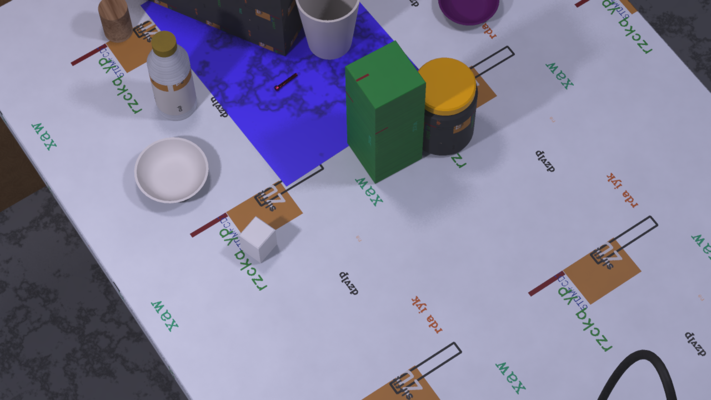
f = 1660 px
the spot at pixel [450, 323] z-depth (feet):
6.5
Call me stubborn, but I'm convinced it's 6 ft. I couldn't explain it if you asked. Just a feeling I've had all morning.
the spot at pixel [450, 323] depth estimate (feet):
6.5
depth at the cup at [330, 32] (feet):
6.8
